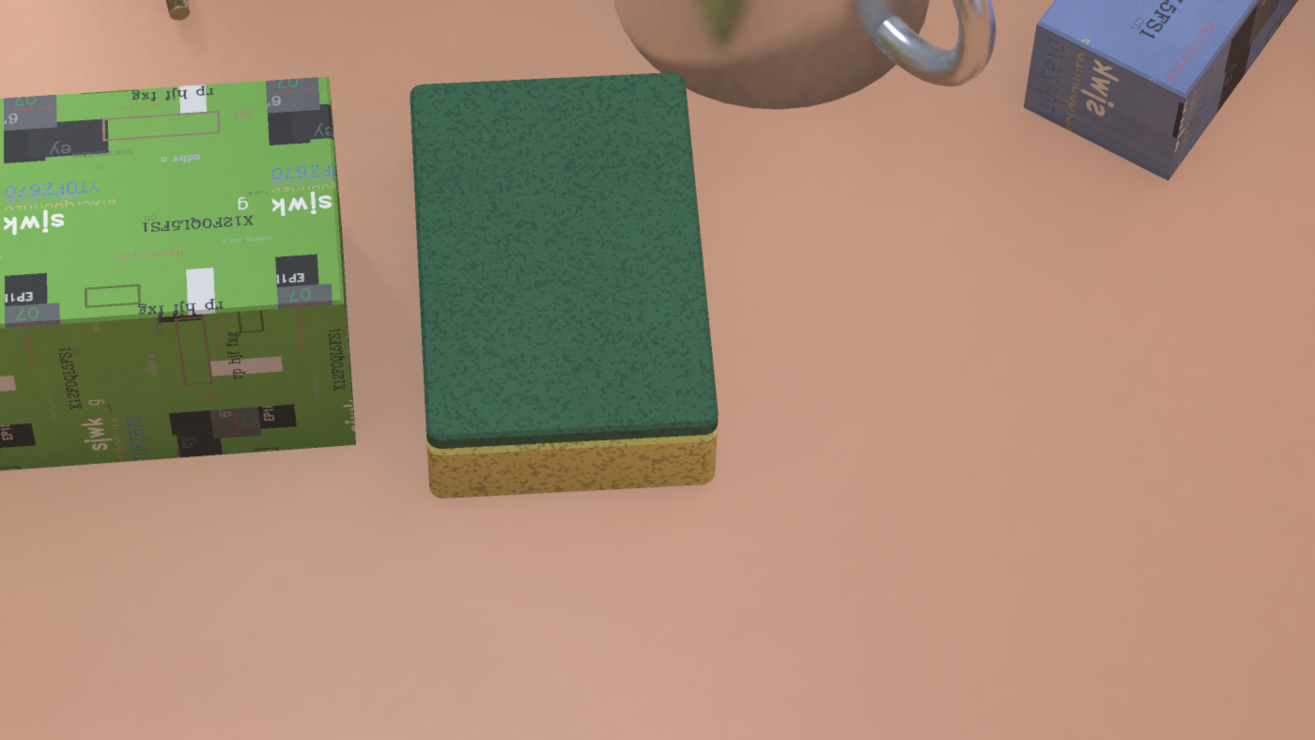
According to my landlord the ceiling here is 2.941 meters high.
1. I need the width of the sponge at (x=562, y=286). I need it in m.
0.074
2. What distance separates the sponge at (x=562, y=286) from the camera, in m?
0.998
